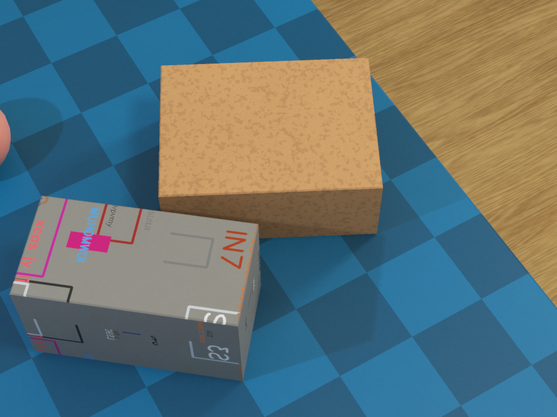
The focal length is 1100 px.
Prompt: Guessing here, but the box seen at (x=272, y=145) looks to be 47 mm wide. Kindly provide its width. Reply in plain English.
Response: Close to 132 mm.

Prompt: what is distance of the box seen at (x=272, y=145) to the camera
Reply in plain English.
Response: 668 mm, roughly.

